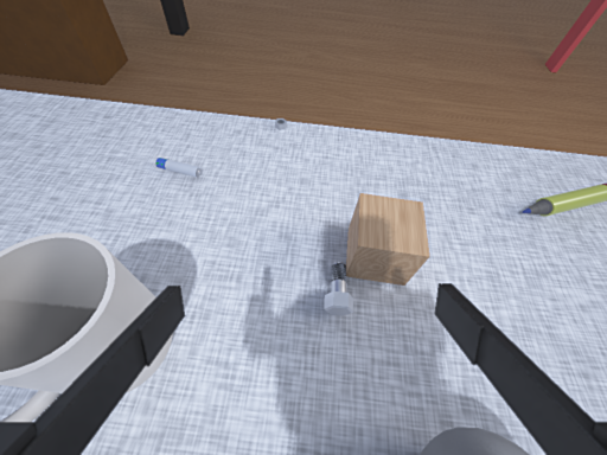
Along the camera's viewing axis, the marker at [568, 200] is 27.4 centimetres out.
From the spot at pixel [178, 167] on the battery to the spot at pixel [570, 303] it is 36.7 centimetres.
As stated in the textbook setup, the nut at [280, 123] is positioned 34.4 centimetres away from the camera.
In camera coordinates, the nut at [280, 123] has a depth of 34.4 centimetres.
